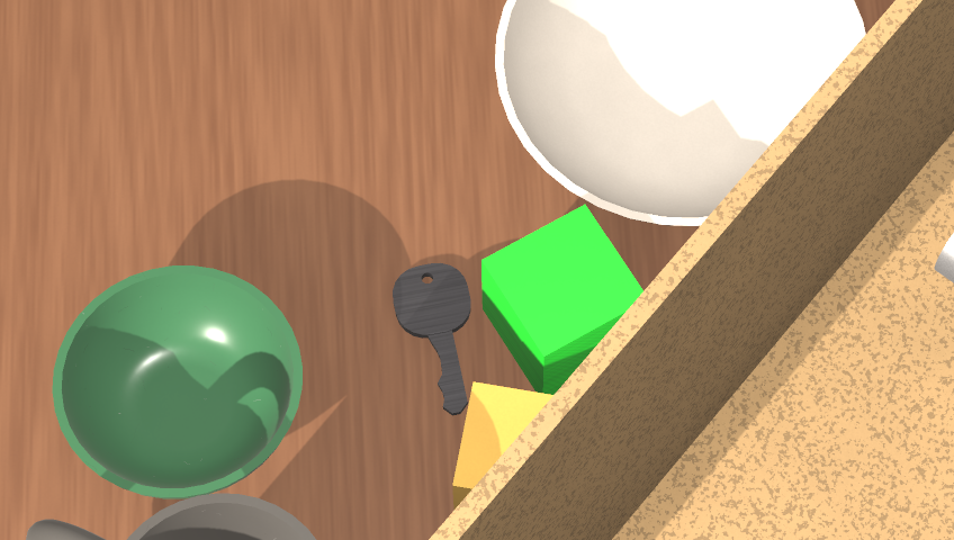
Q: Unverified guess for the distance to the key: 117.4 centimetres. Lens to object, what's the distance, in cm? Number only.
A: 91.2
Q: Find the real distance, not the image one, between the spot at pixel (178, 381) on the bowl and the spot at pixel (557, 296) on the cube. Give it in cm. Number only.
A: 13.1
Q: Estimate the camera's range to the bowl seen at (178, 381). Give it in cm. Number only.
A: 90.3
